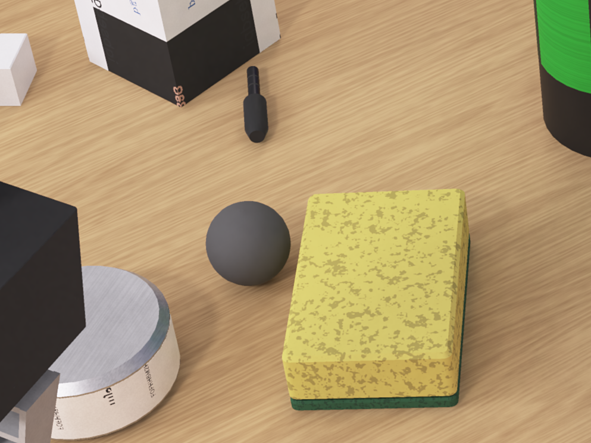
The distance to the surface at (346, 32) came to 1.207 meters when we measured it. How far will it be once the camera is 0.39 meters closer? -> 0.817 meters
